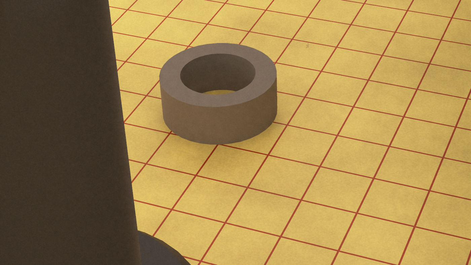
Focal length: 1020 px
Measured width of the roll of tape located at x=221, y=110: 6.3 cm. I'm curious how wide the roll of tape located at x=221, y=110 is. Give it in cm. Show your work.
Actual size ~ 6.3 cm (as stated)
Answer: 6.3 cm
